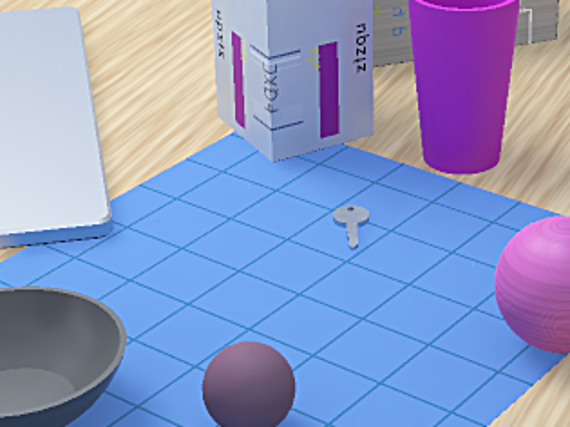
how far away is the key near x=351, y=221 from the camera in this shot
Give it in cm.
97.1 centimetres.

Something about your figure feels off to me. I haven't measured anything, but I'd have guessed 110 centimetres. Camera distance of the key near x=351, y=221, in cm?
97.1 centimetres.

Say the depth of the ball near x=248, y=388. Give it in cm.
78 centimetres.

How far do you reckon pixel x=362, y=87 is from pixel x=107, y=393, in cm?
29.7 centimetres.

